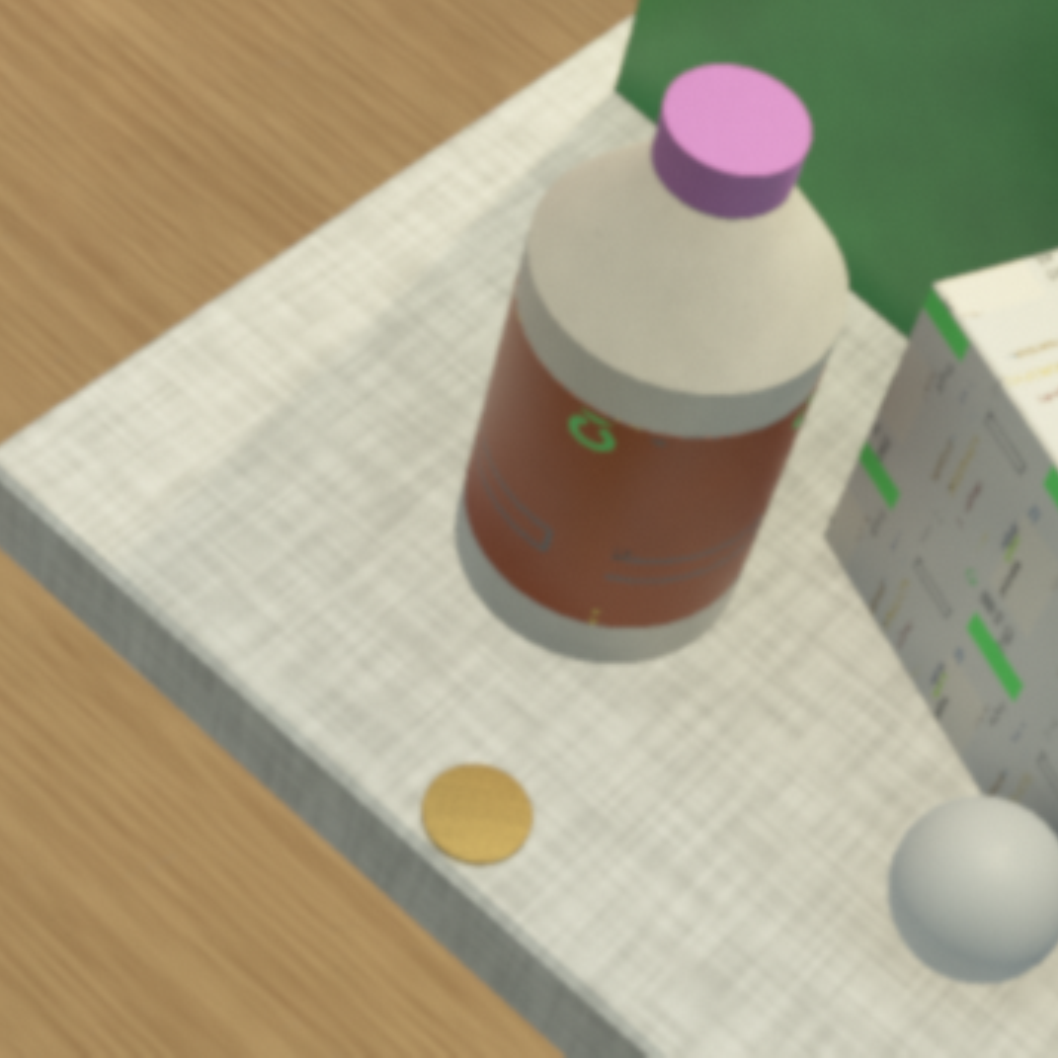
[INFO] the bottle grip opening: 66 mm.
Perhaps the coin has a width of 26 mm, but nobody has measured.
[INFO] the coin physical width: 24 mm.
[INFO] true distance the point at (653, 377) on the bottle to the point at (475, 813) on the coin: 111 mm.
